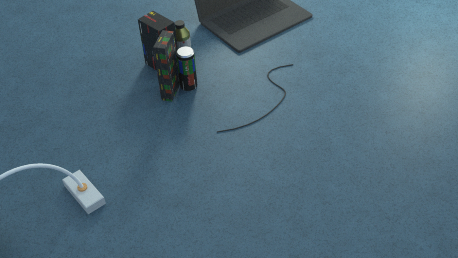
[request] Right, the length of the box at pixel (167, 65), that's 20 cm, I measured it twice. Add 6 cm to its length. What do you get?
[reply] 26 cm
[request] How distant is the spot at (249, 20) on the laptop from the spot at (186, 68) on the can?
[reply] around 38 cm
